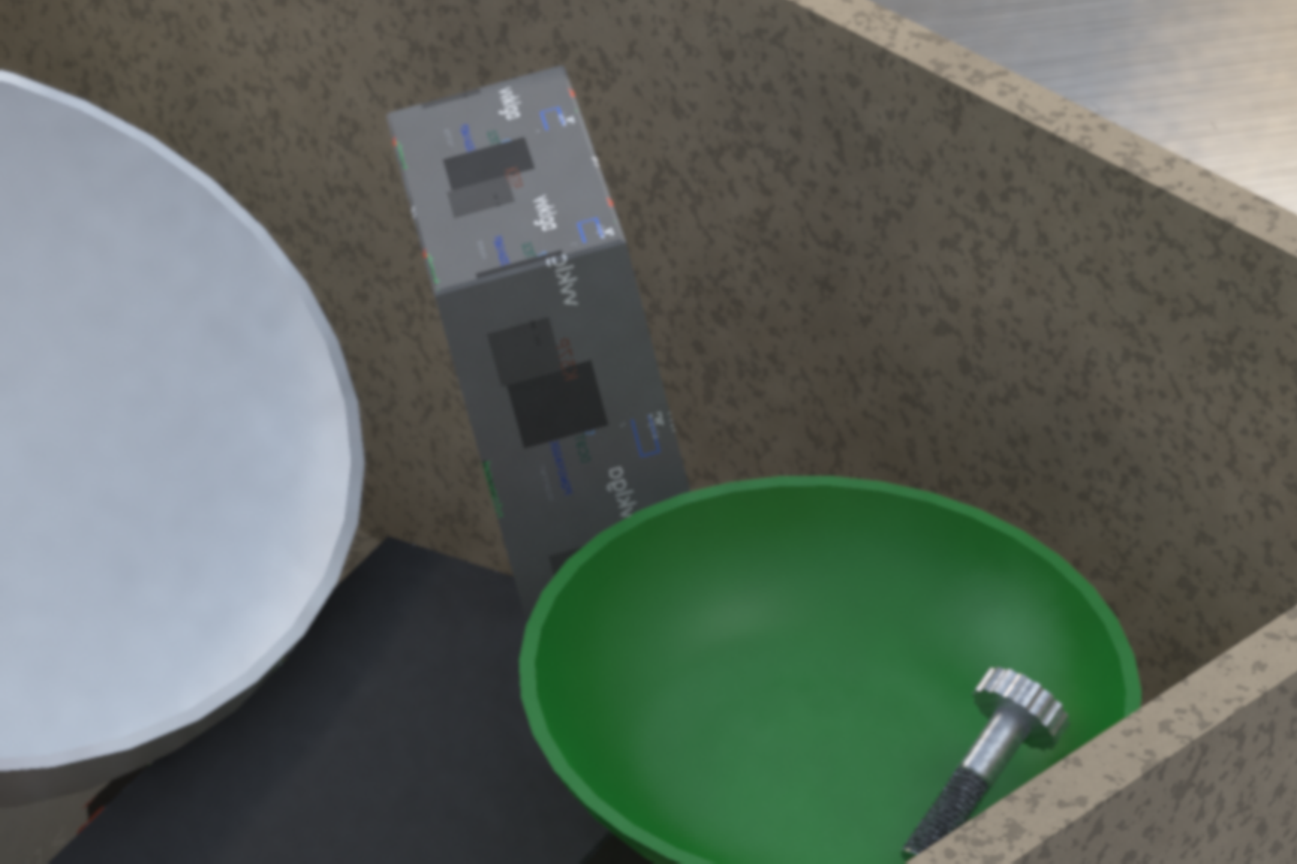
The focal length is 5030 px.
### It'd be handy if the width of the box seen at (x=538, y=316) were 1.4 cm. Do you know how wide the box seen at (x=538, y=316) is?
3.9 cm, roughly.

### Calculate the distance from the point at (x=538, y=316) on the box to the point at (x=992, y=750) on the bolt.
The distance is about 12.9 cm.

